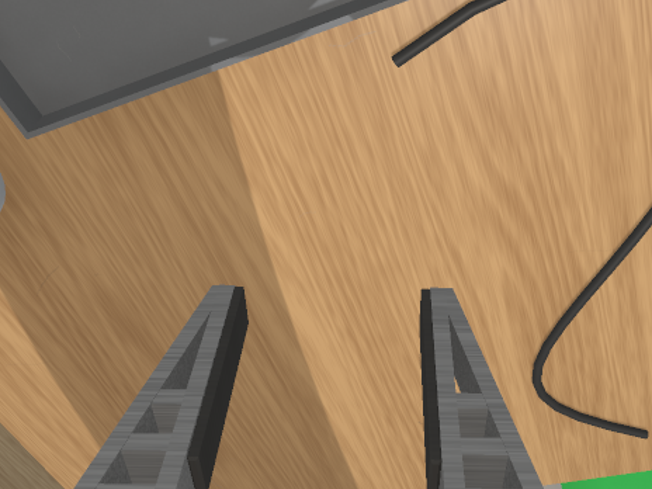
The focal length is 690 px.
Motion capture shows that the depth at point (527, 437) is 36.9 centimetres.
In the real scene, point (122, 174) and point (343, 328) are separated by 12.1 centimetres, point to point.
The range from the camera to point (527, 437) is 36.9 centimetres.
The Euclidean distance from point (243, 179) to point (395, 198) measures 6.2 centimetres.
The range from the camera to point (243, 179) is 27.8 centimetres.
